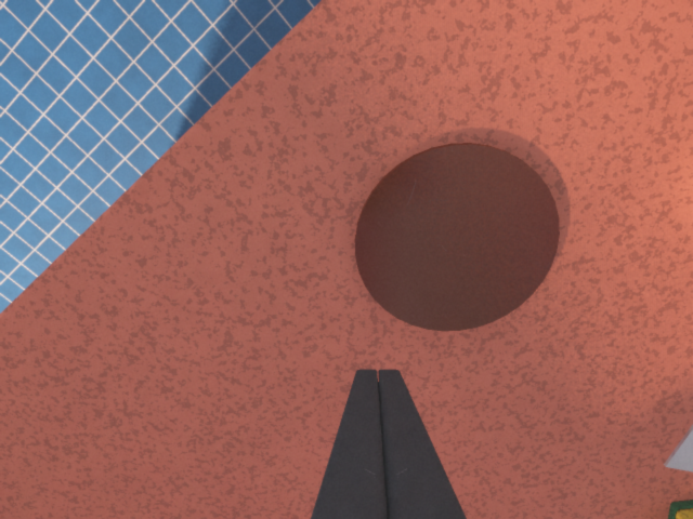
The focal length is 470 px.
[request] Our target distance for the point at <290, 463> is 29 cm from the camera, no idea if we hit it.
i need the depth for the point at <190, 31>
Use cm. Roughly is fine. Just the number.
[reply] 97
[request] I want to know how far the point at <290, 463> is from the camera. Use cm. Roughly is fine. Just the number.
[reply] 32
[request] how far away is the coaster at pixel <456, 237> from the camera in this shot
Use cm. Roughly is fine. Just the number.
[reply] 24
